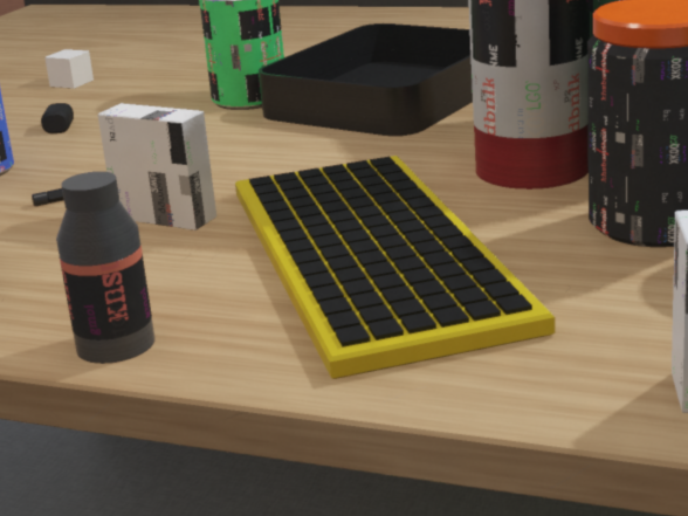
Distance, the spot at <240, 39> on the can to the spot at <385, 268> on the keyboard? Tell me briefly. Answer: Looks like 0.437 meters.
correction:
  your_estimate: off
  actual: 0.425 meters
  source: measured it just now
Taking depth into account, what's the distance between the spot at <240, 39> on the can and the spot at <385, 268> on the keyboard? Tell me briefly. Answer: That's given as 0.425 meters.
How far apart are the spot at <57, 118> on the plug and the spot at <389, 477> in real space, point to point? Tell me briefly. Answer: It comes to 0.825 meters.
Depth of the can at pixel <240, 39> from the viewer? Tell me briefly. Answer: It's 1.067 meters away.
